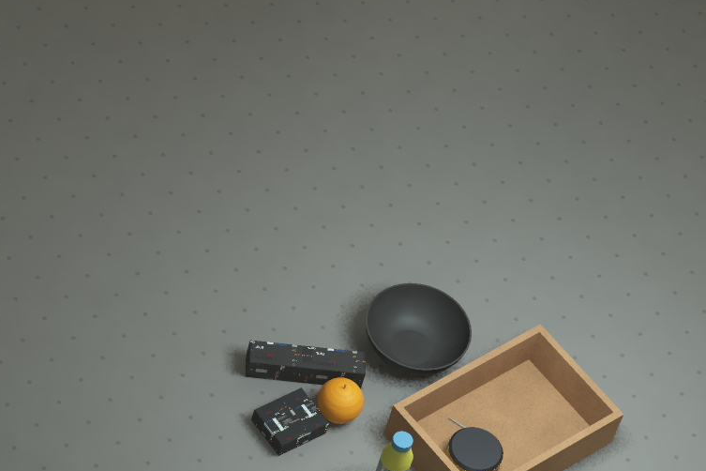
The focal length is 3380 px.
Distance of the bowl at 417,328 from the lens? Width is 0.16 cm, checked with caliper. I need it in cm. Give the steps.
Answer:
0.16 cm can't be right, so I'll go by the picture.
Actual size ≈ 16.3 cm
Edges: (366, 329), (471, 329)
Apparent size = 471 - 366 = 105 px
Depth = focal length · actual size / apparent size = 3380 · 16.3 / 105 = 524.7 cm
